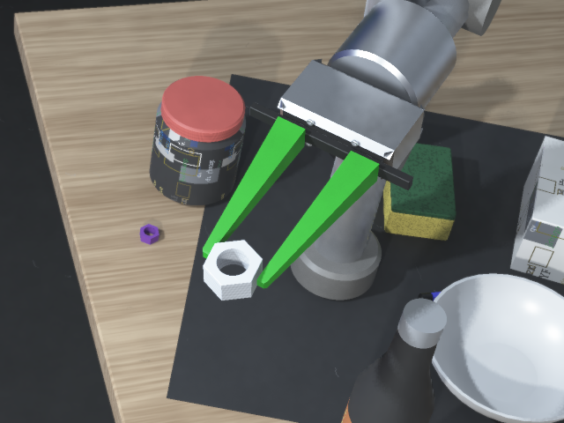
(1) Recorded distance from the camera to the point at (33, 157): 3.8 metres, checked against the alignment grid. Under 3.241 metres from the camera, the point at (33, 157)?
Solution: no
